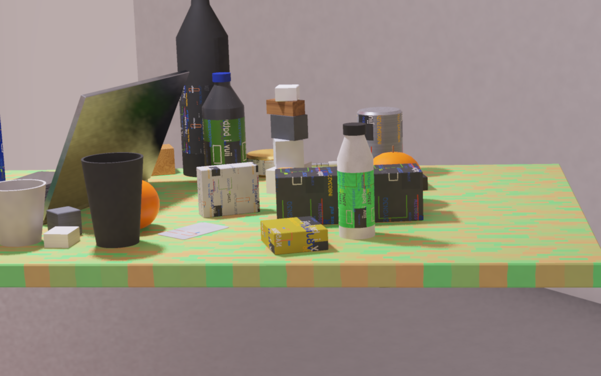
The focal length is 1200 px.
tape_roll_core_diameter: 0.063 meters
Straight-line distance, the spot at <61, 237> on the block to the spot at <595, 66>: 2.84 meters.
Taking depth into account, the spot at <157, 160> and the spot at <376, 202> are 0.53 meters apart.
